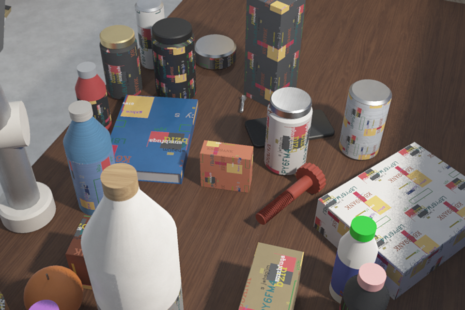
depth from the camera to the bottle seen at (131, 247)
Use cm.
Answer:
49.1 centimetres.
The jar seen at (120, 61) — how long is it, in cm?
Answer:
12.4 centimetres.
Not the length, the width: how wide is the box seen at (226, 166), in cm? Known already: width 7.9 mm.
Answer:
Roughly 7.9 centimetres. The 7.9 mm figure must have the wrong number or unit.
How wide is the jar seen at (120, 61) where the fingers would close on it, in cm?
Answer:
6.4 centimetres.
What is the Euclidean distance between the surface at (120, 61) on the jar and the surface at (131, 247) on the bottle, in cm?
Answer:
57.1 centimetres.
